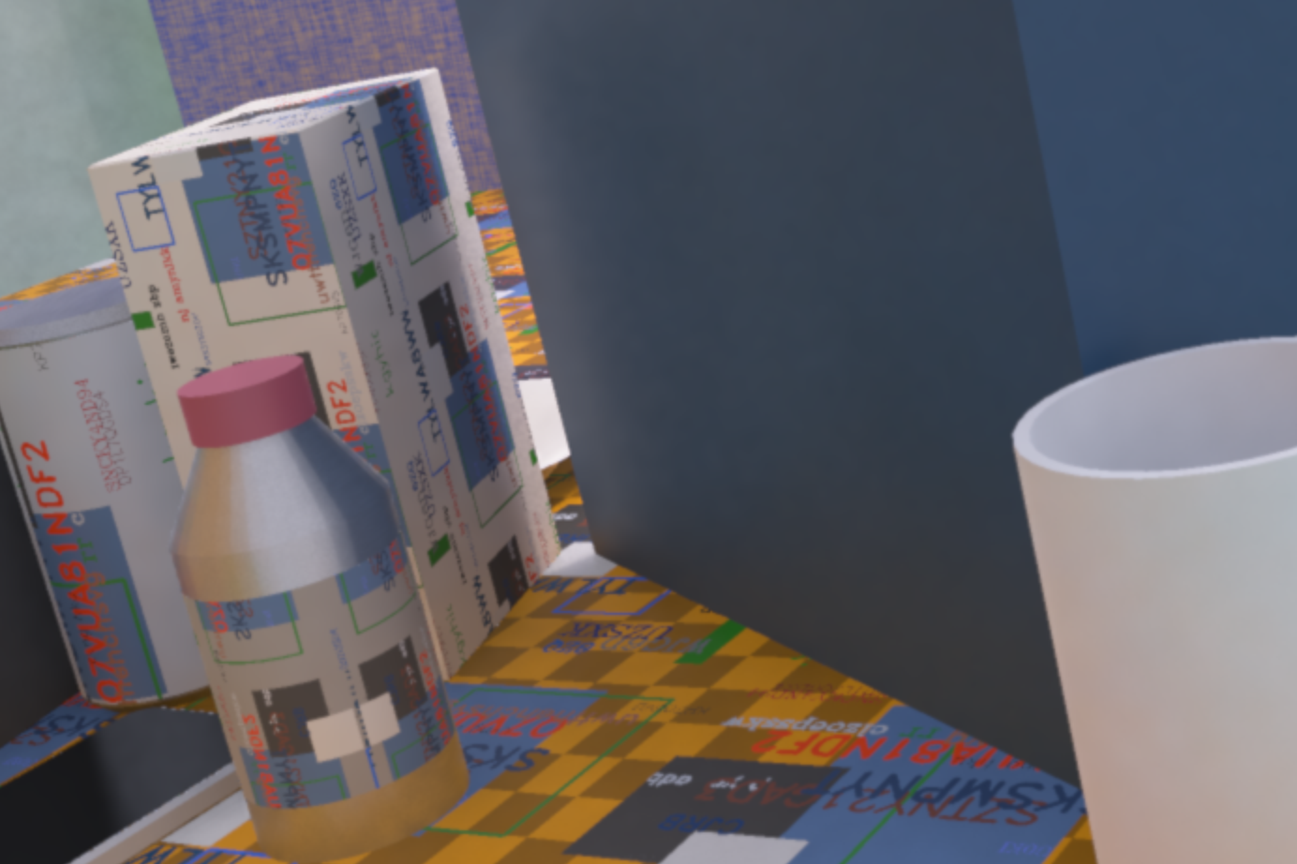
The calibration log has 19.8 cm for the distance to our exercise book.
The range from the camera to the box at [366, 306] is 60.6 cm.
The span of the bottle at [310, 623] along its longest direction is 12.2 cm.
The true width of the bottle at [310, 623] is 5.2 cm.
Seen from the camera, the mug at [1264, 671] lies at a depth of 36.8 cm.
